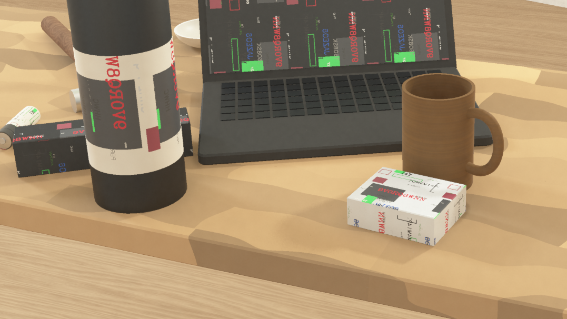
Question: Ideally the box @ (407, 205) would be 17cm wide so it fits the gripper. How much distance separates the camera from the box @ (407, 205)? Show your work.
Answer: Physical size: about 9.8 cm
Endpoints: (351, 193), (459, 217)
Apparent size = sqrt((459 - 351)^2 + (217 - 193)^2) = 111 px
Focal length: about 1010 px
Distance = focal length * physical size / apparent size = 1010 * 9.8 / 111 = 89.2 cm
